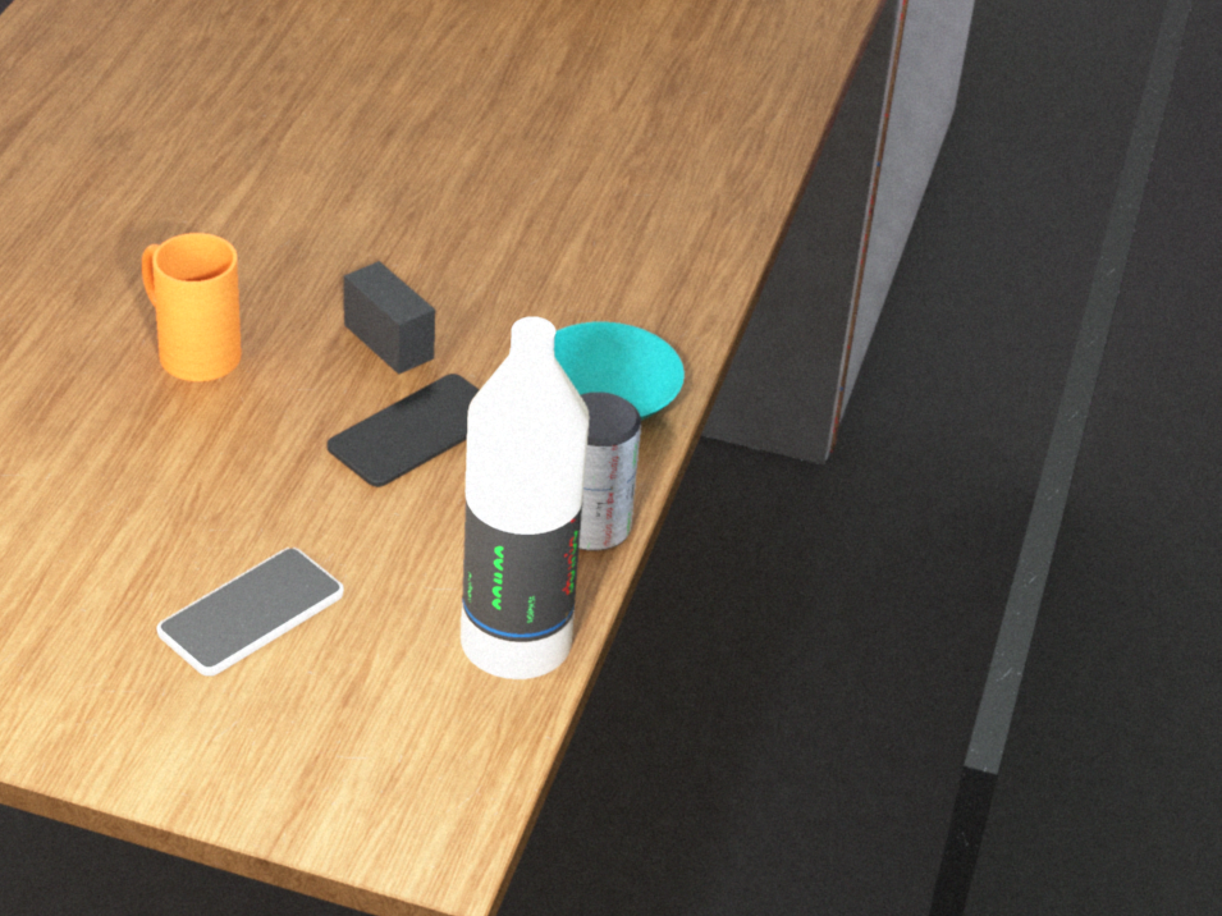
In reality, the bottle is 0.09 metres wide.
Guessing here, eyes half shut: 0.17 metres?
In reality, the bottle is 0.09 metres wide.
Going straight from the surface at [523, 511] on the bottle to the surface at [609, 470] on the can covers 0.18 metres.
